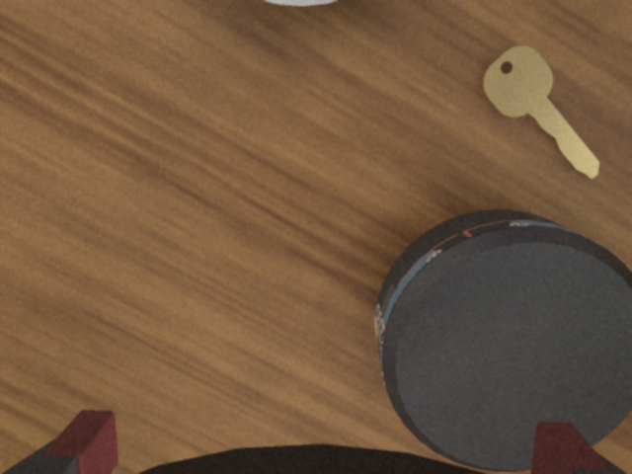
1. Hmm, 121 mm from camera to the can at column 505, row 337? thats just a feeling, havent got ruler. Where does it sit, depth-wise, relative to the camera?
148 mm
